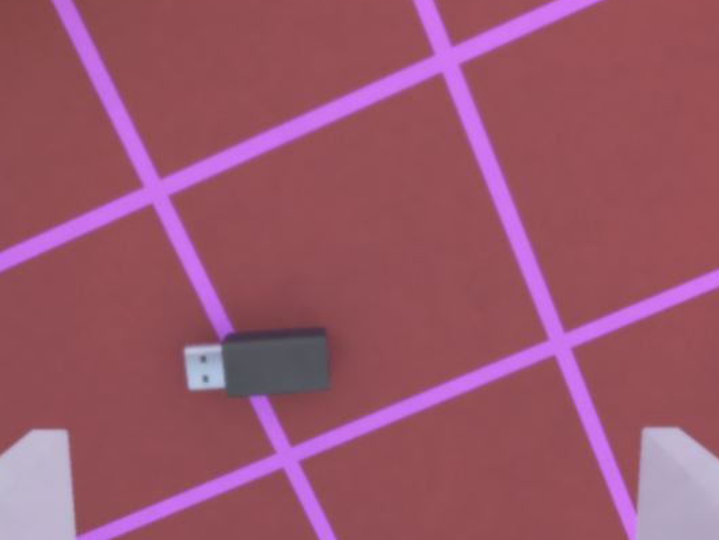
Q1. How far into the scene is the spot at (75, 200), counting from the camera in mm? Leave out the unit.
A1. 124

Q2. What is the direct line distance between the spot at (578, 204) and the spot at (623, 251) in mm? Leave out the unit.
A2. 12

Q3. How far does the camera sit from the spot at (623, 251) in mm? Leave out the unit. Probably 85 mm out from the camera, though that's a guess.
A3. 129

